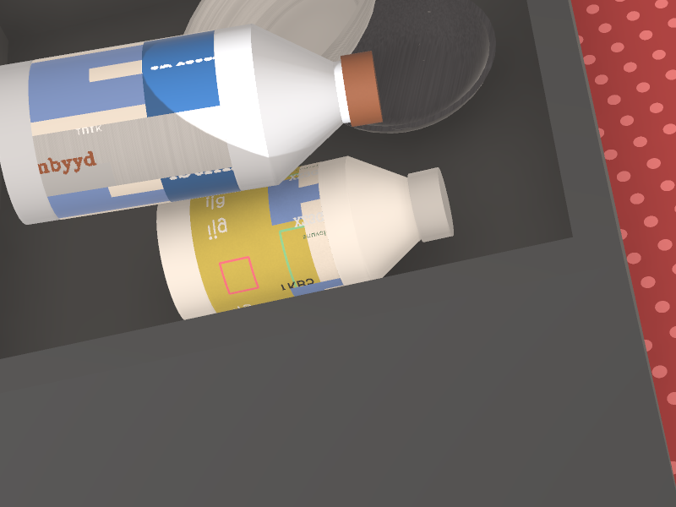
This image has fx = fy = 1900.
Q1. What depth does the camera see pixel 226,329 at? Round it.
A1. 0.56 metres.

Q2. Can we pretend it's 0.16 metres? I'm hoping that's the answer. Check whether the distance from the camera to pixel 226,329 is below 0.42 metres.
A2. Nope.

